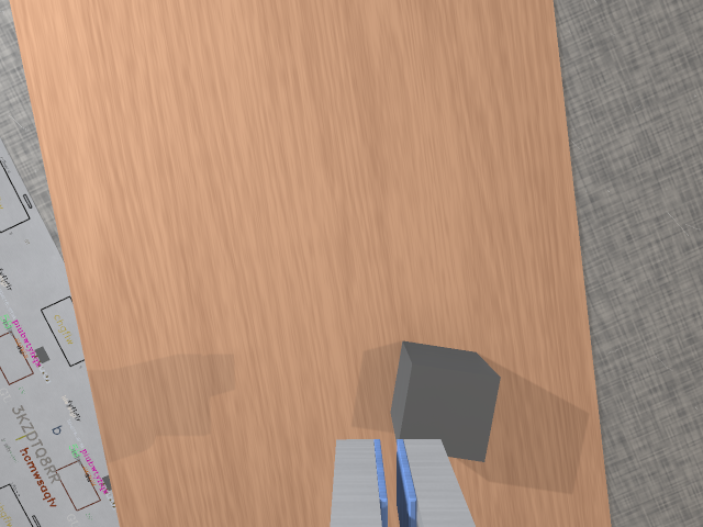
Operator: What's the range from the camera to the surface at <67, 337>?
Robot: roughly 105.1 cm
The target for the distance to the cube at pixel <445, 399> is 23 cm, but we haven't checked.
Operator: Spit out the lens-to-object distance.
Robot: roughly 24.7 cm
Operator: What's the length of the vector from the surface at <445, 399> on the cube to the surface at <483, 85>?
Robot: roughly 19.1 cm
